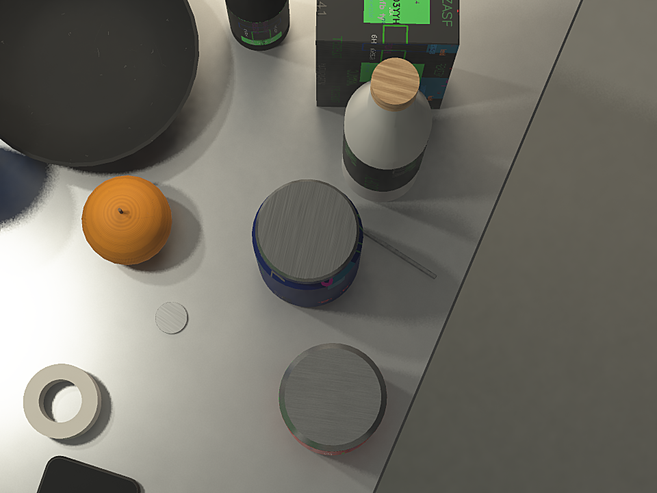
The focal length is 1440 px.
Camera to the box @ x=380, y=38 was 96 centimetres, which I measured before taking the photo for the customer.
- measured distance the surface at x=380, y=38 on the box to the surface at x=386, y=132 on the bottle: 6.6 centimetres
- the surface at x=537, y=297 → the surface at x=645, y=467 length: 25.7 centimetres
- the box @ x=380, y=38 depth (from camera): 96 centimetres
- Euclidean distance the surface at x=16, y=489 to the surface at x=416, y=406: 86.2 centimetres
